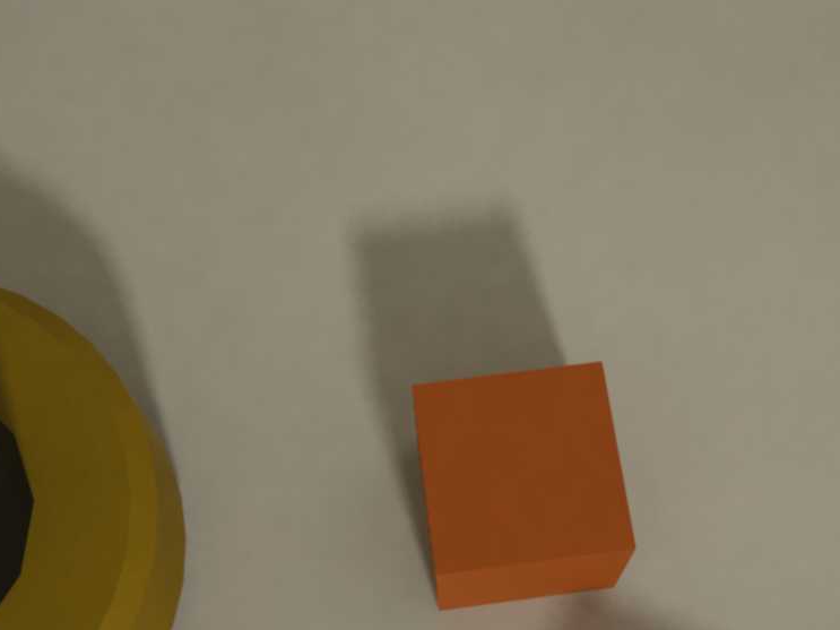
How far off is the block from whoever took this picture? 24.1 centimetres.
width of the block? 3.6 centimetres.
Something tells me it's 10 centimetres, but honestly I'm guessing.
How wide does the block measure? 3.6 centimetres.
